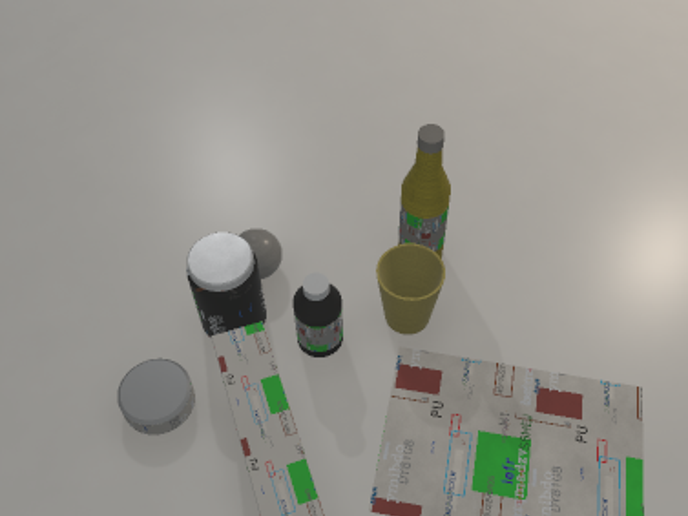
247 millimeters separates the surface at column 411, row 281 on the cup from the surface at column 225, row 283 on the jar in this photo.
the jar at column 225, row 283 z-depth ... 925 millimeters.
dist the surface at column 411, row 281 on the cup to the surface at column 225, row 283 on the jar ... 247 millimeters.
